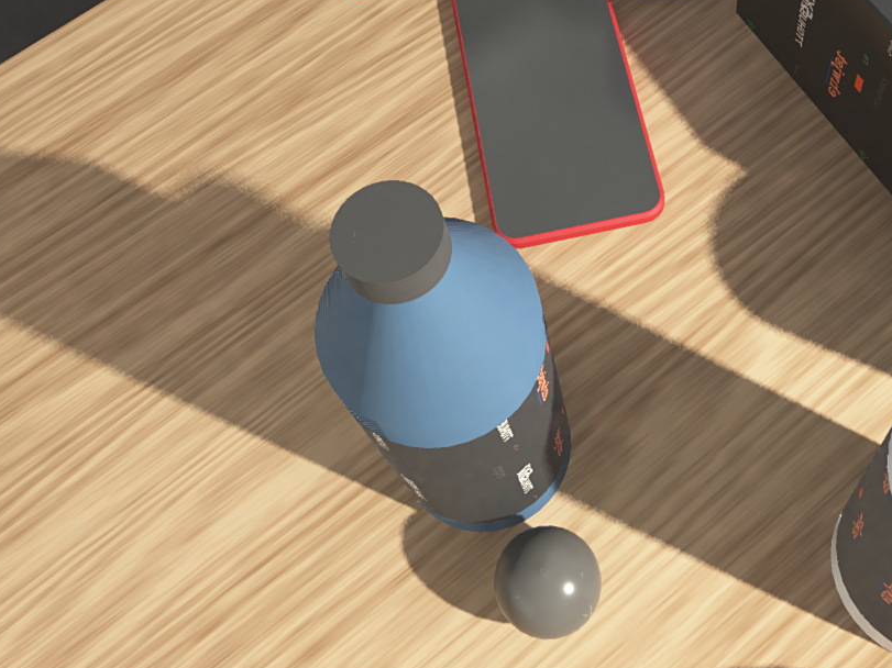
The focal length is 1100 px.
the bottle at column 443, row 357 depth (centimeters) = 30.4
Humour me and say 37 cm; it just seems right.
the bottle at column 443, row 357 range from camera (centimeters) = 30.4
